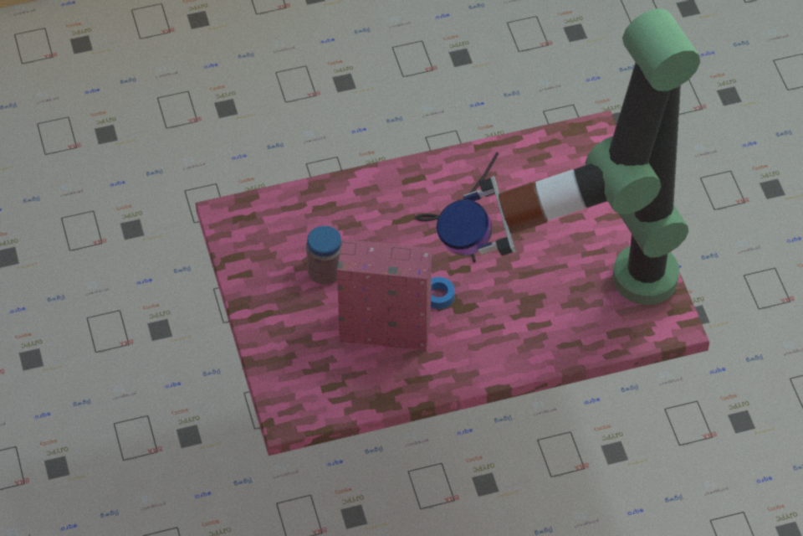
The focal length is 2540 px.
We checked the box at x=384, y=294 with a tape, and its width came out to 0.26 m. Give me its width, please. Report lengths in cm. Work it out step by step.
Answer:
Actual span ~ 26.0 cm (as stated)
So the width is 26.0 cm.
